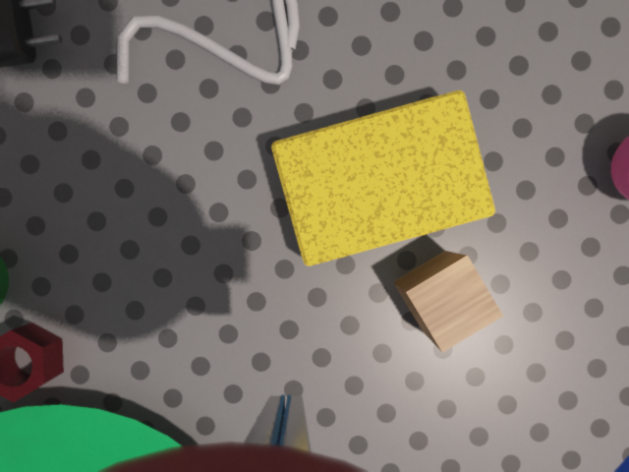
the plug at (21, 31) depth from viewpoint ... 21.4 cm
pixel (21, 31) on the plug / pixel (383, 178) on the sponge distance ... 19.6 cm
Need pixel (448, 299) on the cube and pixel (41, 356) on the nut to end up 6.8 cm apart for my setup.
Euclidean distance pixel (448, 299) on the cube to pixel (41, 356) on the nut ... 20.3 cm
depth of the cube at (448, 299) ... 19.7 cm
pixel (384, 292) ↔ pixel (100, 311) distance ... 15.4 cm
